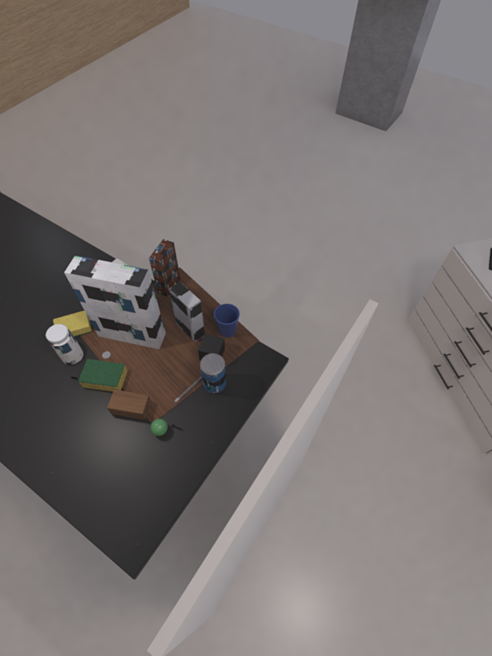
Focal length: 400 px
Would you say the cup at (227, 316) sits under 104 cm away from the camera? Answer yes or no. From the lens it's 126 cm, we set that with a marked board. No.
